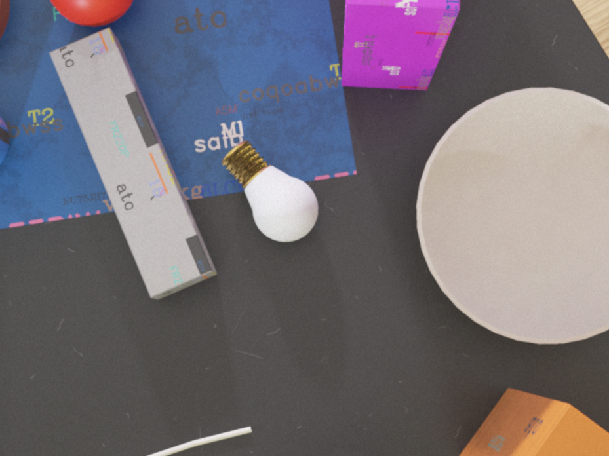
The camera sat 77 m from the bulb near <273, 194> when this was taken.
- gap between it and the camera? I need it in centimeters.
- I think there's been a mix-up: it looks like 77.1 centimetres, not 77 m.
